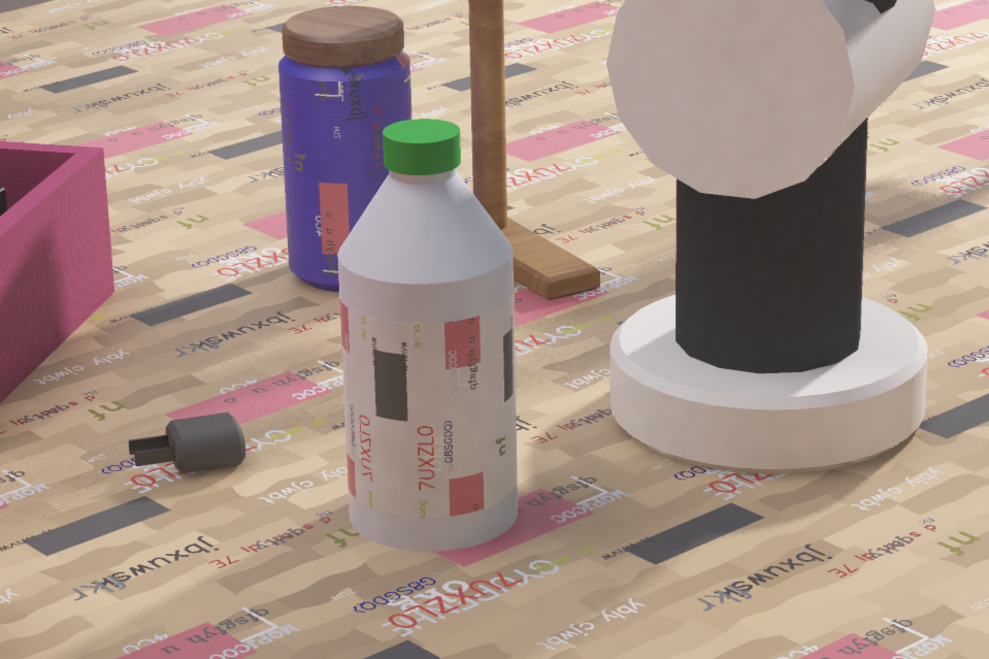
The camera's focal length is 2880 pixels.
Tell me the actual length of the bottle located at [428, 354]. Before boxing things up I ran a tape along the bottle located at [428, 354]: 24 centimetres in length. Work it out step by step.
Real size: about 24.0 cm (given)
No estimate is needed, so the answer is 24.0 cm.
